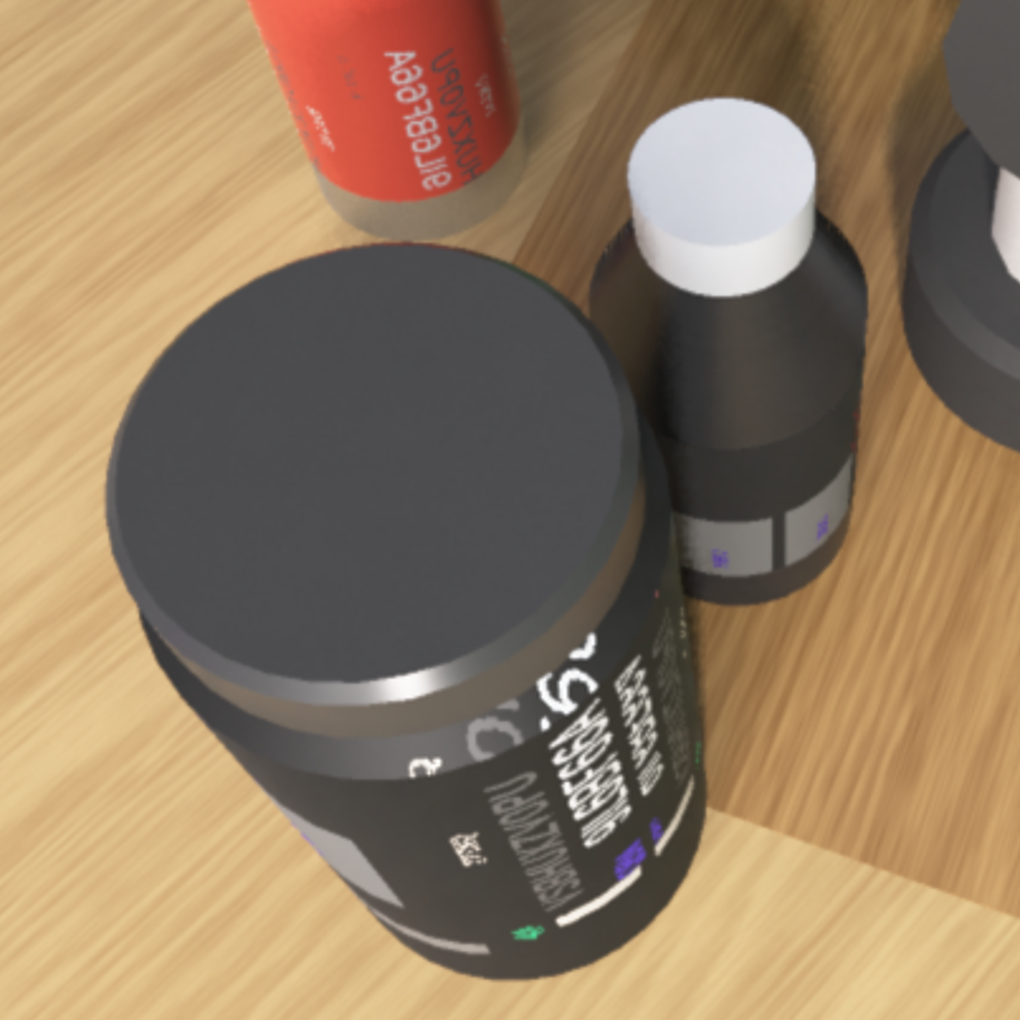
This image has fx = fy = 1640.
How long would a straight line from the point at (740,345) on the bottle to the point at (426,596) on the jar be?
9.6 cm
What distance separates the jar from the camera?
19.6 cm
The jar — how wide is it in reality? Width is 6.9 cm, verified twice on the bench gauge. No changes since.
6.9 cm
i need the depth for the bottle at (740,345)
28.5 cm
